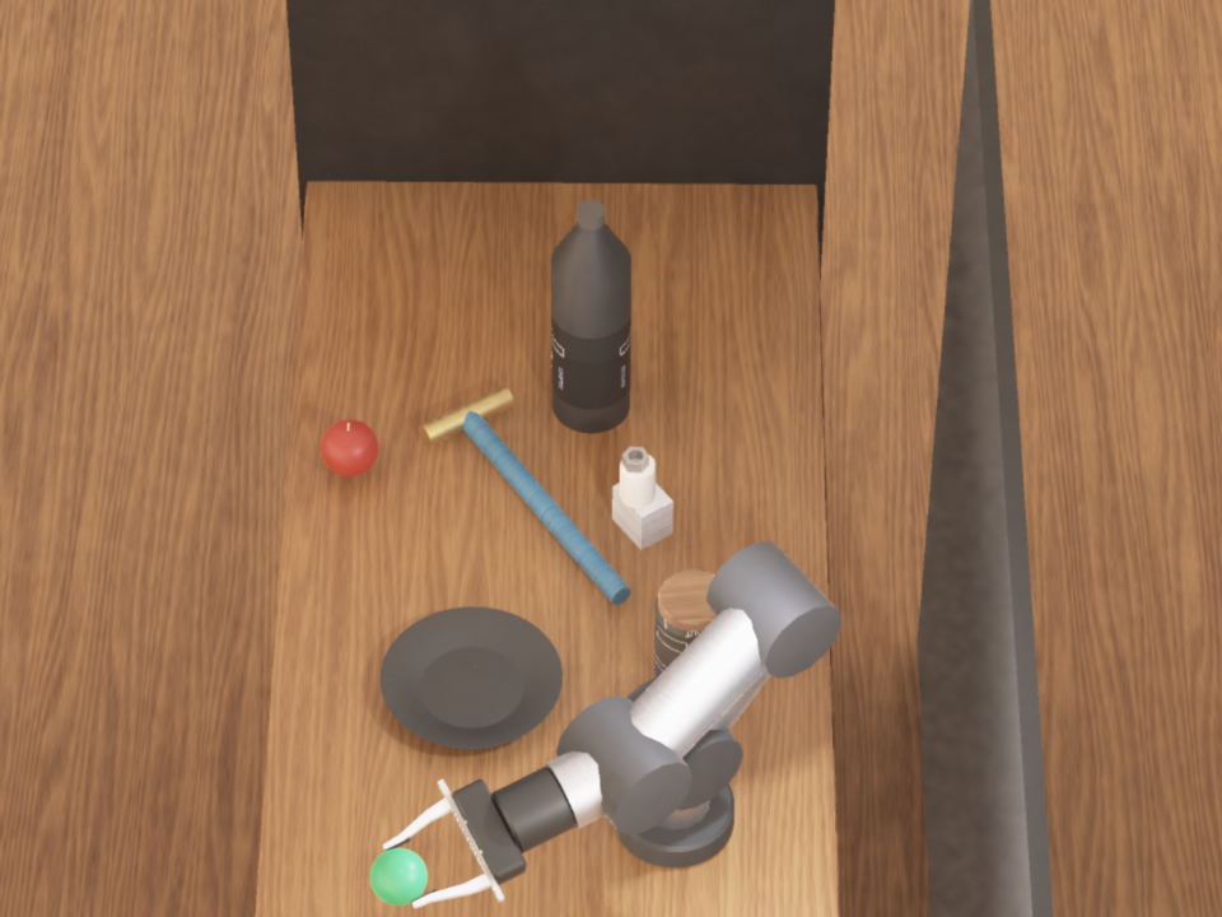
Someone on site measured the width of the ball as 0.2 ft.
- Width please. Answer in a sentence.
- The width across the ball works out to 0.2 ft.
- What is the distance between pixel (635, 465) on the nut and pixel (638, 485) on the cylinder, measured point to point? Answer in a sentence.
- The vector from pixel (635, 465) on the nut to pixel (638, 485) on the cylinder has a length of 0.1 ft.
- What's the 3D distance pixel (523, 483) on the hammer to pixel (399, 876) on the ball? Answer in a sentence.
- In the real scene, pixel (523, 483) on the hammer and pixel (399, 876) on the ball are separated by 2.5 ft, point to point.
